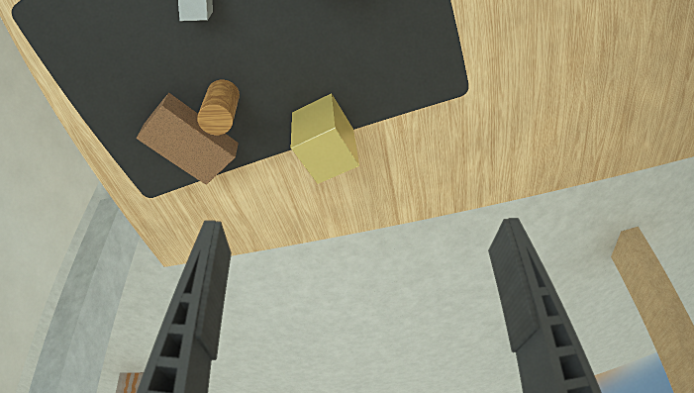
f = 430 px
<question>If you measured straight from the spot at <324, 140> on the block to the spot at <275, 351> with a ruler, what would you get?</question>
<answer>about 2.573 m</answer>
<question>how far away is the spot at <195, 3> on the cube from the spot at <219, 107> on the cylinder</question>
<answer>about 0.103 m</answer>
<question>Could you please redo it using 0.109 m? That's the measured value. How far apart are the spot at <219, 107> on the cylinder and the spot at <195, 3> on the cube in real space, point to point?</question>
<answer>0.109 m</answer>
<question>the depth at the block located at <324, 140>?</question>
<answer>about 0.437 m</answer>
